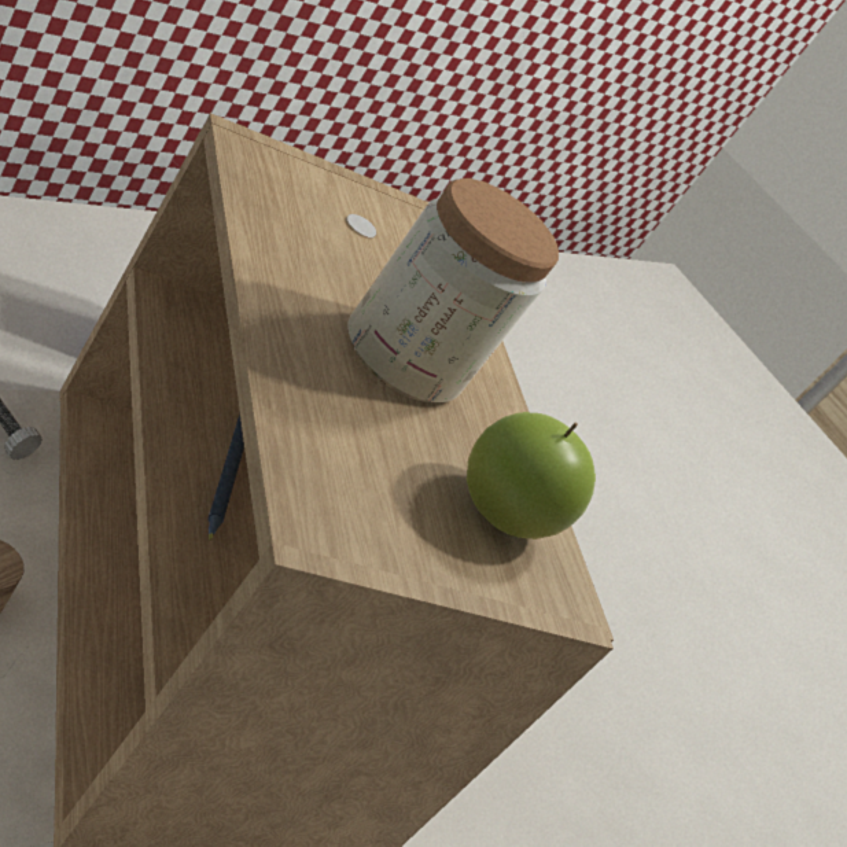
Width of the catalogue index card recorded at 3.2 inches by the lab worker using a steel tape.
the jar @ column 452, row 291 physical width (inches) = 3.2
